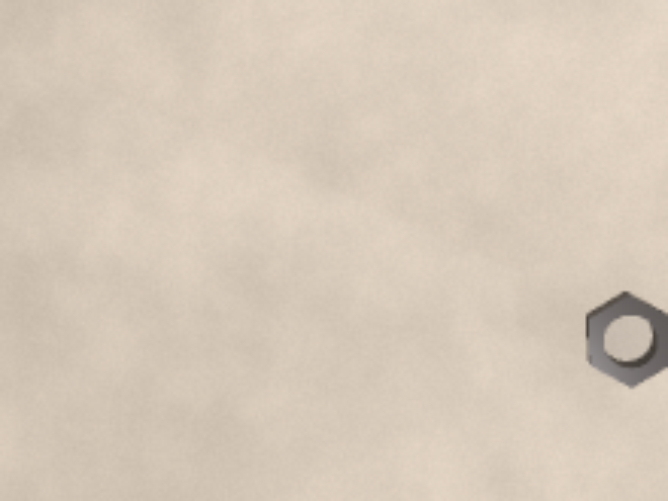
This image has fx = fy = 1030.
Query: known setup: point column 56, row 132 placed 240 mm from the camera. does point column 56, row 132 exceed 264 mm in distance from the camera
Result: Nope
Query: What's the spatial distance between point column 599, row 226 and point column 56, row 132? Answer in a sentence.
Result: I get 124 mm.
